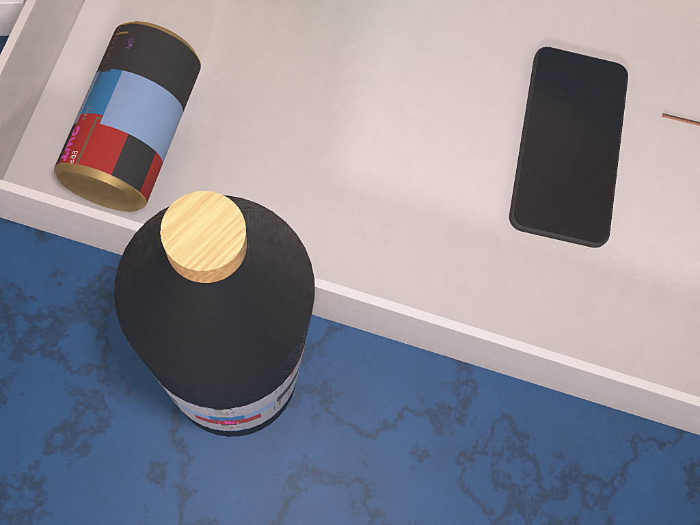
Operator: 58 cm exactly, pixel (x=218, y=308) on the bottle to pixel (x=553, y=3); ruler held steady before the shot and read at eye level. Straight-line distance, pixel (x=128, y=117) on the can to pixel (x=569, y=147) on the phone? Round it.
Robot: 39 cm
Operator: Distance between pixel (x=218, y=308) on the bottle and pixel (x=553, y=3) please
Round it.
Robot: 58 cm
